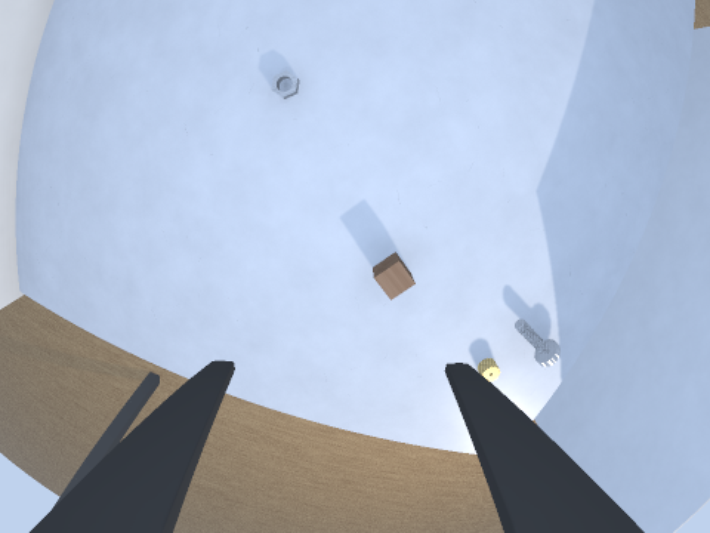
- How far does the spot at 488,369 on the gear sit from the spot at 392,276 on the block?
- About 20 centimetres, straight-line.
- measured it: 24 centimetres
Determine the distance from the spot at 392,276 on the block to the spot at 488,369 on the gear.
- 24 centimetres
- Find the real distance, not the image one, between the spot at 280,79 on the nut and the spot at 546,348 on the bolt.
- 57 centimetres
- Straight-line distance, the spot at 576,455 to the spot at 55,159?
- It comes to 126 centimetres.
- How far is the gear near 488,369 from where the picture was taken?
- 51 centimetres.
